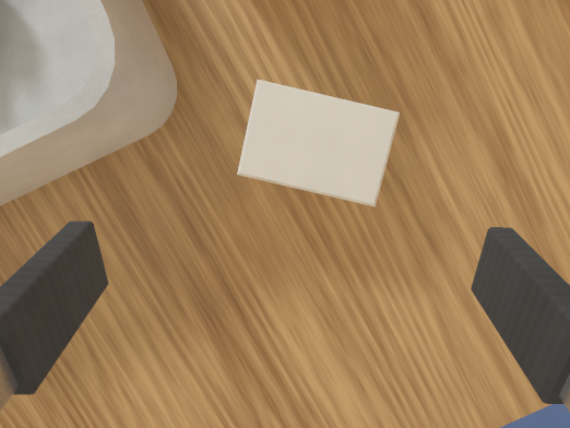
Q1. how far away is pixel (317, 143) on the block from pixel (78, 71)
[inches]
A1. That's roughly 5.6 in.

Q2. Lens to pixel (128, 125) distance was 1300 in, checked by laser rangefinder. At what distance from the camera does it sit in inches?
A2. 1300 in can't be right. It looks like about 7.5 in.

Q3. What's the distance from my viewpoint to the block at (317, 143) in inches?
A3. That's 7 in.

